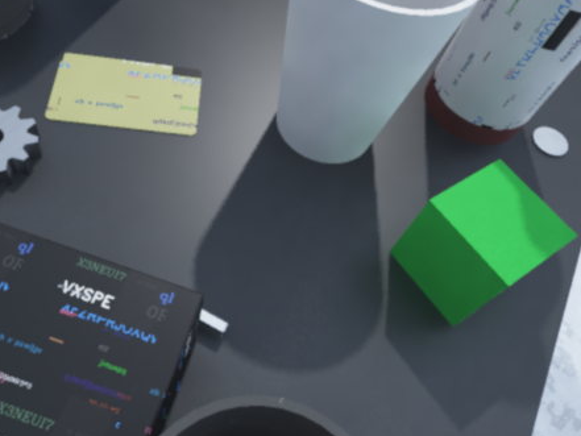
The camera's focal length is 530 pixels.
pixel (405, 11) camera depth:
0.22 m.
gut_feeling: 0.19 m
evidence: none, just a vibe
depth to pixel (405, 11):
0.22 m.
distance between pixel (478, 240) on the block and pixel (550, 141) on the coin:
0.16 m.
